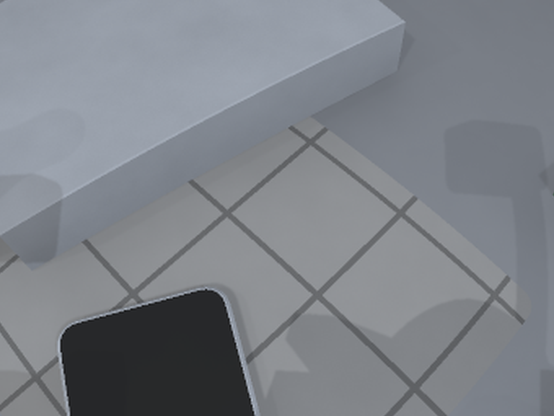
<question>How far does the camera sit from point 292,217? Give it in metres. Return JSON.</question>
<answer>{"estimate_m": 0.261}</answer>
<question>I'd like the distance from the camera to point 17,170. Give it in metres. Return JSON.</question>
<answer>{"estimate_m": 0.232}</answer>
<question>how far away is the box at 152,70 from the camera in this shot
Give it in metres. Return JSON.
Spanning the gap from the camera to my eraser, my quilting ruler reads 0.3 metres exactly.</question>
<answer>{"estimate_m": 0.26}</answer>
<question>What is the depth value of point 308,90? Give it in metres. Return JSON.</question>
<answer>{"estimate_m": 0.273}</answer>
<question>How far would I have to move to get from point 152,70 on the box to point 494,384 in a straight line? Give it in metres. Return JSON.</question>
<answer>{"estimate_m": 0.209}</answer>
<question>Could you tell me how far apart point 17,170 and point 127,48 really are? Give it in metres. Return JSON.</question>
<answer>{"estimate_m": 0.085}</answer>
